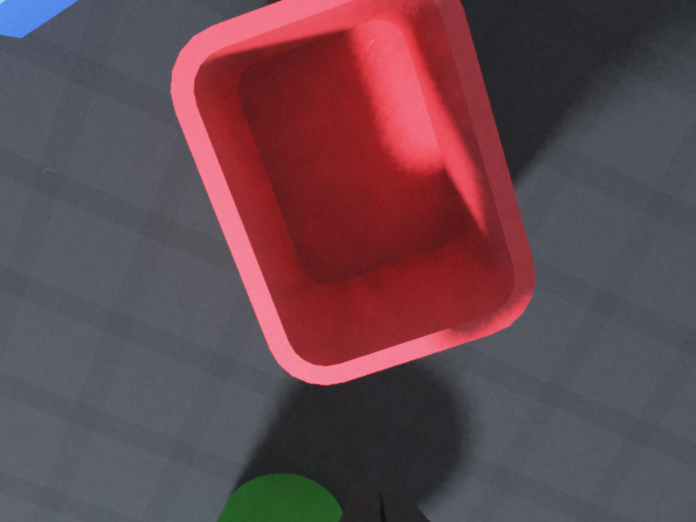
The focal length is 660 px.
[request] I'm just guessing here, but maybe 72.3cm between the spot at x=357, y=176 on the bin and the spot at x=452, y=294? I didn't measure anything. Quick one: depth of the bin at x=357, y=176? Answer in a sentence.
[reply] In camera coordinates, the bin at x=357, y=176 has a depth of 24.1cm.
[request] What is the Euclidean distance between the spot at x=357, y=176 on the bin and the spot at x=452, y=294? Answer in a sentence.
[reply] In the real scene, the spot at x=357, y=176 on the bin and the spot at x=452, y=294 are separated by 6.5cm, point to point.
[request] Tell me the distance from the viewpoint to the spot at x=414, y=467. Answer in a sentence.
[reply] The z-distance from the camera to the spot at x=414, y=467 is 27.5cm.
